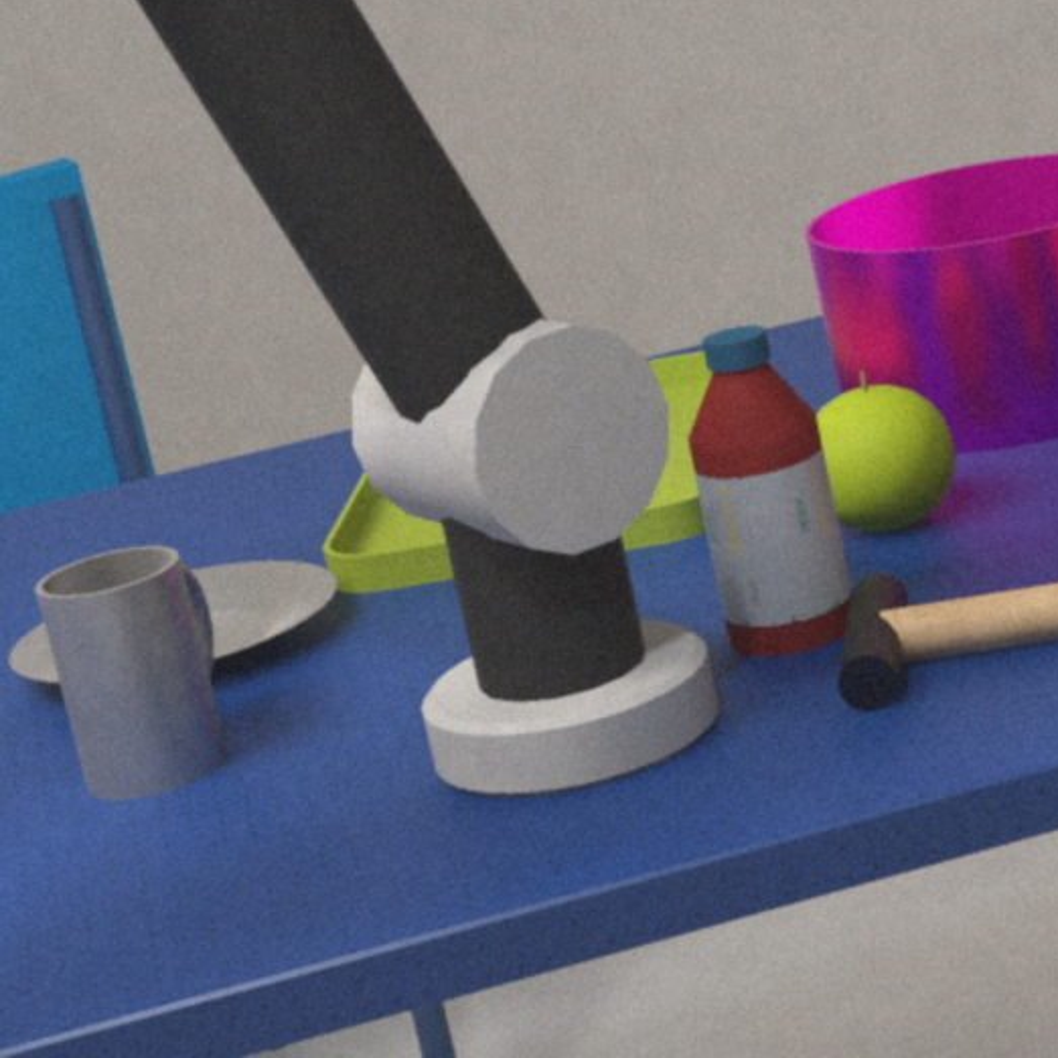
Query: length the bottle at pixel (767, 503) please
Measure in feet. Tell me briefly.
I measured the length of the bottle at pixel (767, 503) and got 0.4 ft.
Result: 0.4 ft.
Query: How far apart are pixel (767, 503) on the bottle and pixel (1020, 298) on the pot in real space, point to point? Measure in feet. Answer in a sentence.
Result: It comes to 0.8 ft.
